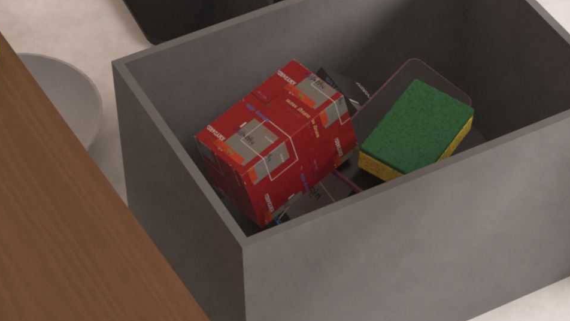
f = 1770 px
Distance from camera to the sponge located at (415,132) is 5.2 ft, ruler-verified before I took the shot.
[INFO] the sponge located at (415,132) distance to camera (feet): 5.2
